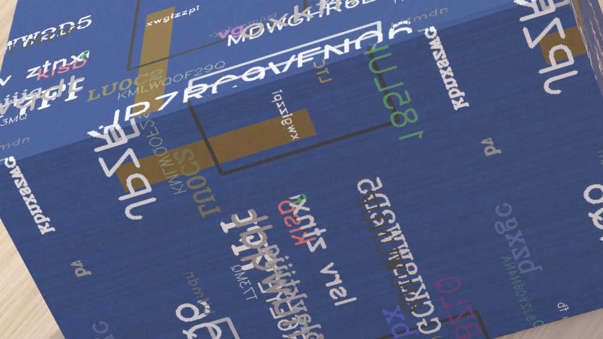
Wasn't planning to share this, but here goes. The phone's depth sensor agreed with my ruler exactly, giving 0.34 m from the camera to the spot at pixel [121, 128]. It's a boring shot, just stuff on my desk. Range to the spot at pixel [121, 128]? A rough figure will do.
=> 0.34 m.
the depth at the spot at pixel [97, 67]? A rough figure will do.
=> ~0.36 m.
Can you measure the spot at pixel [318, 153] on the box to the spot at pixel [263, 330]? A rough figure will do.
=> ~0.03 m.
